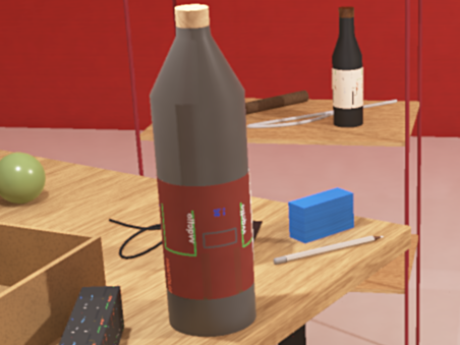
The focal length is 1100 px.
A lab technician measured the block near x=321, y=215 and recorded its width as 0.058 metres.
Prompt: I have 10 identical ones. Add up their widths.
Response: 0.58 metres.

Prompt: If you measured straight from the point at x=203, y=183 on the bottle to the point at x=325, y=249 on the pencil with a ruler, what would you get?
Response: 0.315 metres.

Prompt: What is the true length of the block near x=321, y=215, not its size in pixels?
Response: 0.095 metres.

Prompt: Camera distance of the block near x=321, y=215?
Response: 1.476 metres.

